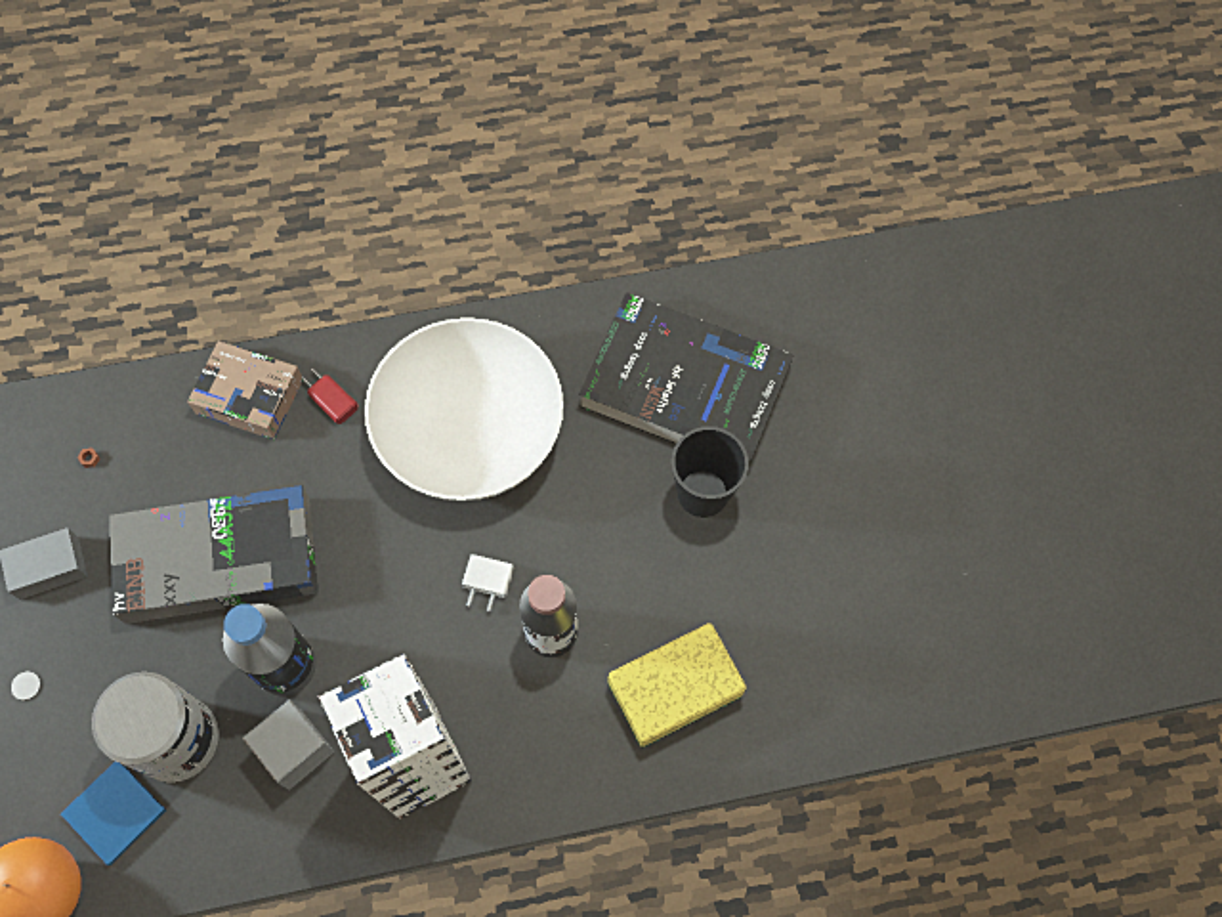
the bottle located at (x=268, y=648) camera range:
106.1 cm
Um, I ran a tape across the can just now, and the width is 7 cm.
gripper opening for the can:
7 cm
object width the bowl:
18 cm
